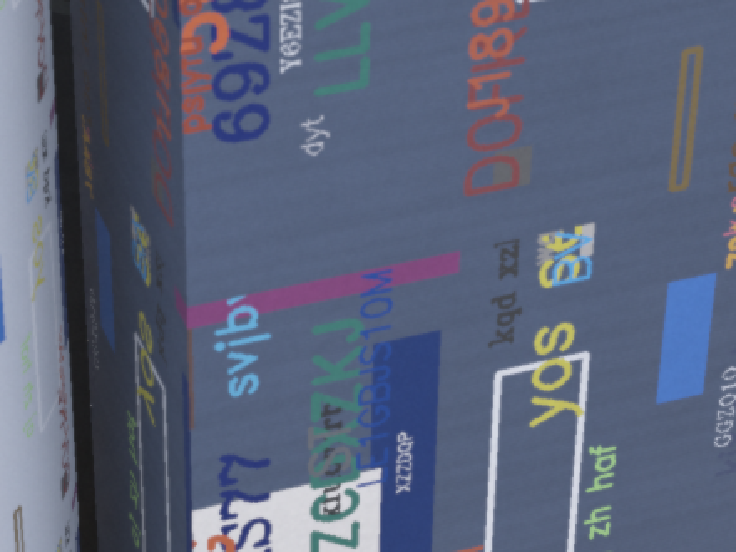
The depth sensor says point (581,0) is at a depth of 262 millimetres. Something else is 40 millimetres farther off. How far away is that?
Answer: 302 millimetres
